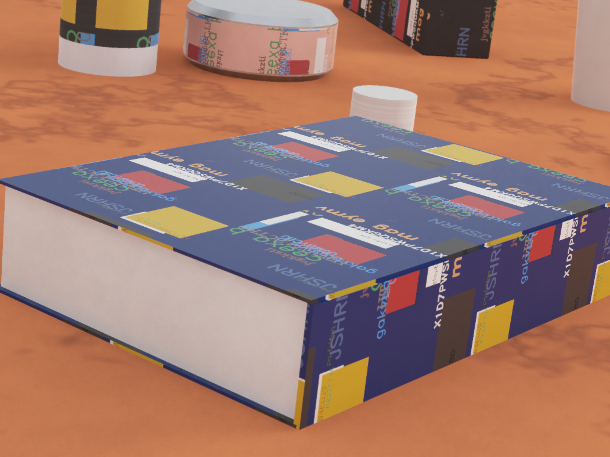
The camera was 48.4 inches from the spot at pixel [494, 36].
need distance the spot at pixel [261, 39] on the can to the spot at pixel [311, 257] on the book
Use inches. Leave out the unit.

19.1

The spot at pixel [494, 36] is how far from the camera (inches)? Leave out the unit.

48.4

